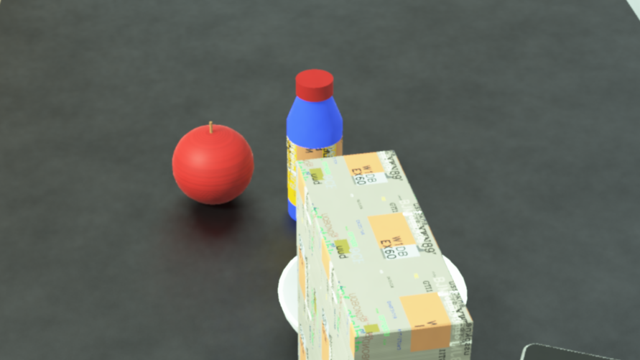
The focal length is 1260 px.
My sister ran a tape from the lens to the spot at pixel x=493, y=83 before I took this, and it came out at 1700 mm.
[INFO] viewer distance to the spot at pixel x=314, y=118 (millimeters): 1360
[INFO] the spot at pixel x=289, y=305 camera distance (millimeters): 1264
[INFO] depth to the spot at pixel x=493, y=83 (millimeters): 1700
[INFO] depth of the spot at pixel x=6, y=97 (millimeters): 1672
